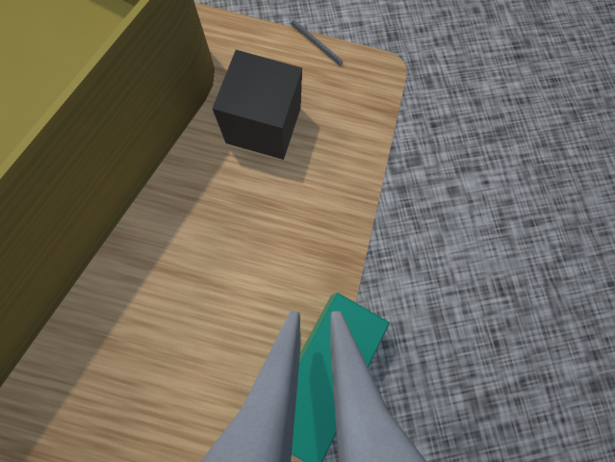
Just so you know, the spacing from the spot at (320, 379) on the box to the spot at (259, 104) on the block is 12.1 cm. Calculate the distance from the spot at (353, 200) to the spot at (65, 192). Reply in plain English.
Measured point to point, the spot at (353, 200) and the spot at (65, 192) are 12.7 cm apart.
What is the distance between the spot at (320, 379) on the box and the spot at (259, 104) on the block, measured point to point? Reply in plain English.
In the real scene, the spot at (320, 379) on the box and the spot at (259, 104) on the block are separated by 12.1 cm, point to point.
